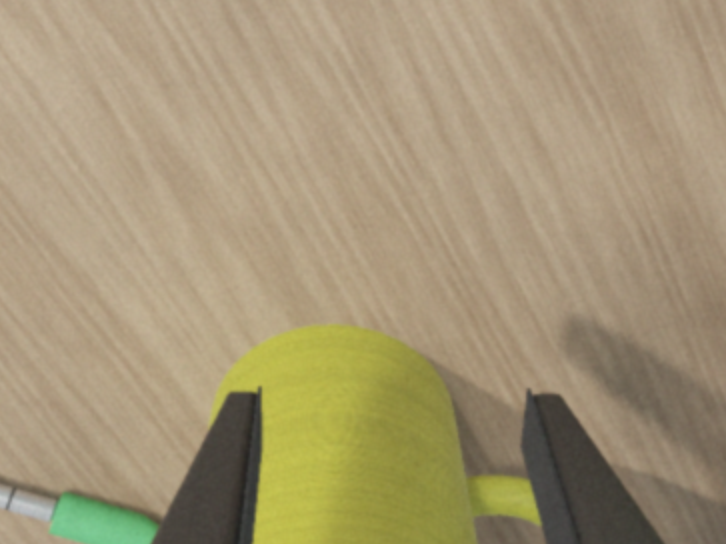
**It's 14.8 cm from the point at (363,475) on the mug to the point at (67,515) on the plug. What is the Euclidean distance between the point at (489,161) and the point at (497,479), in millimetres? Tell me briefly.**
Straight line: 109 millimeters.

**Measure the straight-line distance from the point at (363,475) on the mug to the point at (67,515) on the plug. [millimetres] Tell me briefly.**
I get 148 millimeters.

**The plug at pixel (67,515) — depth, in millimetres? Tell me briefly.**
Depth: 378 millimeters.

